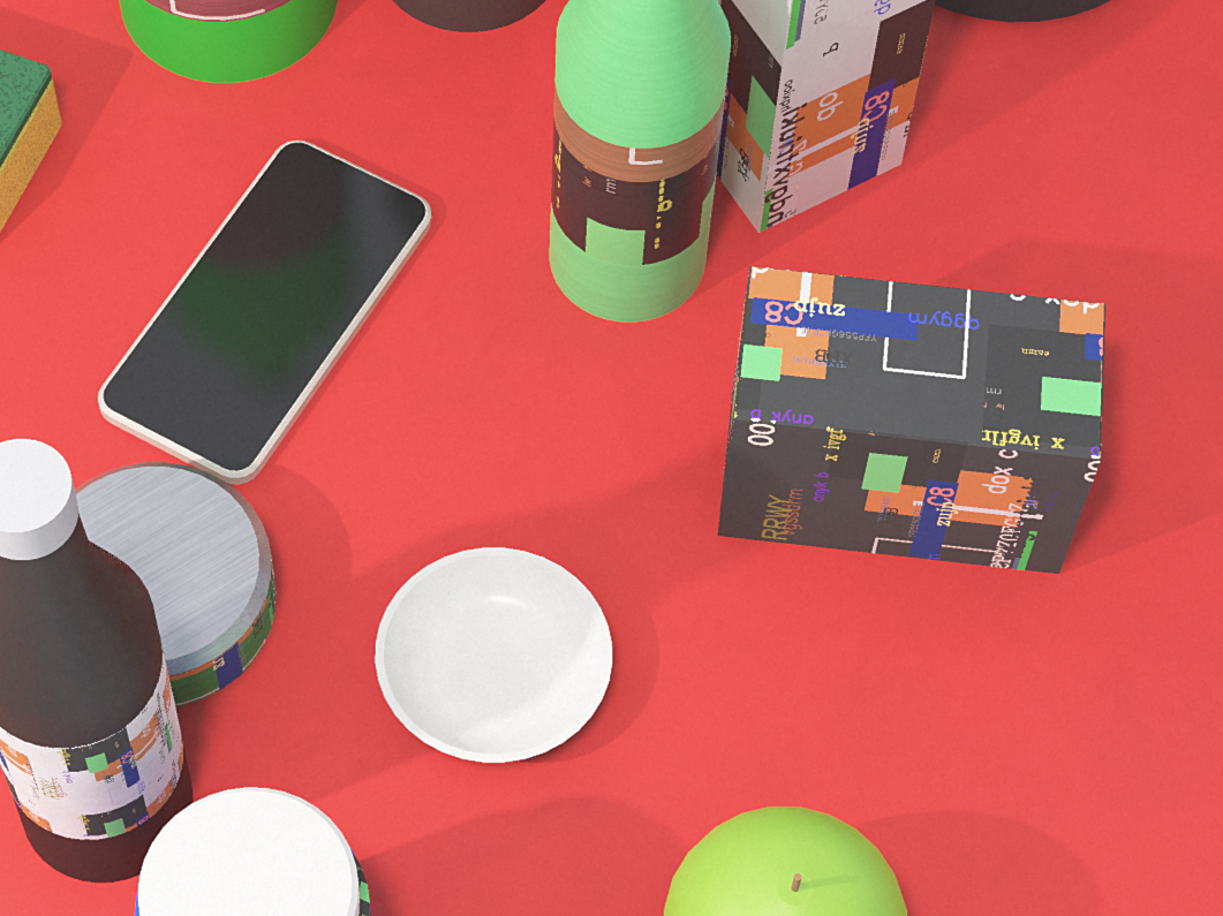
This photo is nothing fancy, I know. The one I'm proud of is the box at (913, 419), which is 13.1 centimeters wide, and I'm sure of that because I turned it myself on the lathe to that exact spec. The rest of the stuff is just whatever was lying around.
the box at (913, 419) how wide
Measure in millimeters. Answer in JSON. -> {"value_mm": 131}
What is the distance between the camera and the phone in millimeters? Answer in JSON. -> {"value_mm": 1211}
